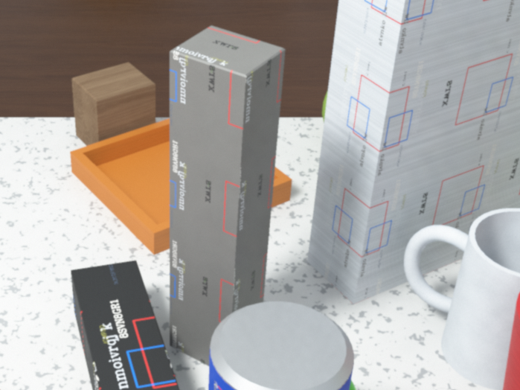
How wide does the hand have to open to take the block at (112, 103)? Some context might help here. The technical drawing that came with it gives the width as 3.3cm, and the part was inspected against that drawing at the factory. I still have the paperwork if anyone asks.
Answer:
3.3cm
